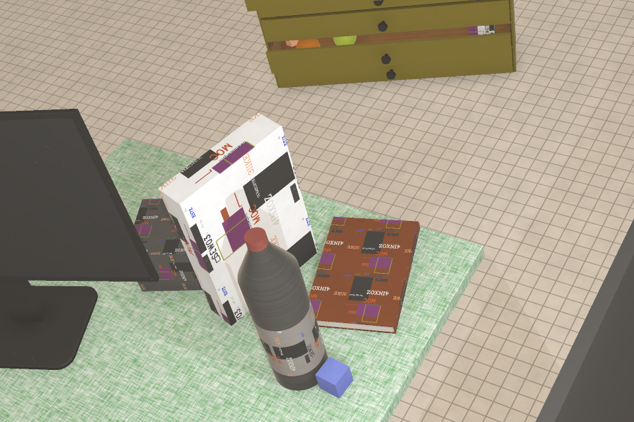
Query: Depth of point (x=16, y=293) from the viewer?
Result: Around 5.4 feet
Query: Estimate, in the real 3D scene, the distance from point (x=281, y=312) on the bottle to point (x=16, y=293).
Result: Around 1.7 feet
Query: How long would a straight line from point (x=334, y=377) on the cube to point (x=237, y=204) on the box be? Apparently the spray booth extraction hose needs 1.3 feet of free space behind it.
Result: Around 1 foot
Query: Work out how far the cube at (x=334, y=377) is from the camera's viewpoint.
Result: Around 4.8 feet
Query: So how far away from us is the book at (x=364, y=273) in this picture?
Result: Around 5.3 feet
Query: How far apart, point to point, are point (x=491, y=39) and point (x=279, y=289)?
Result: Around 5.3 feet
